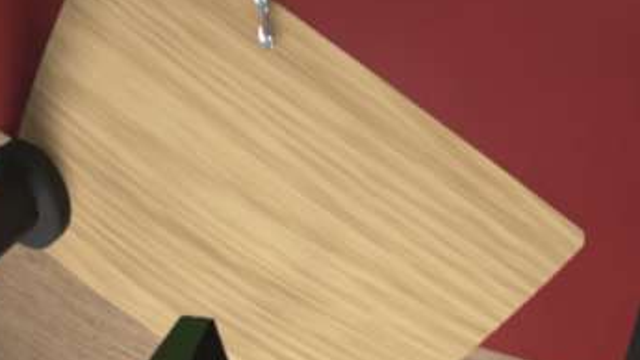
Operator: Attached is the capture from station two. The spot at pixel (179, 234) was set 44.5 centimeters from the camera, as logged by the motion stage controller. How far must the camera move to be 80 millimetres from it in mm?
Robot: That comes to 365 millimetres.
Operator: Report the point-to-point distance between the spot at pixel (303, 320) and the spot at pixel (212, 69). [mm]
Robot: Straight line: 242 millimetres.
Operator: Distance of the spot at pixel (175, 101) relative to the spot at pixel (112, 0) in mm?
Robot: Straight line: 99 millimetres.
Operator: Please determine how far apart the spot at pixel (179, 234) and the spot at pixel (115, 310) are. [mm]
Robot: 1411 millimetres
